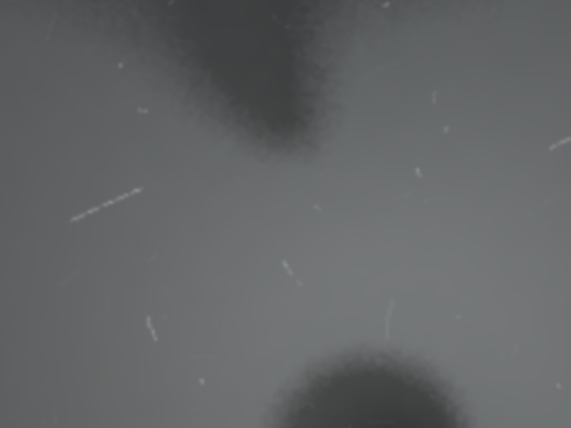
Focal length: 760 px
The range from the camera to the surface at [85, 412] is 0.27 meters.
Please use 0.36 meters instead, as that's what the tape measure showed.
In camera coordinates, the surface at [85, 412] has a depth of 0.36 meters.
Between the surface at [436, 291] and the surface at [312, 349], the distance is 0.06 meters.
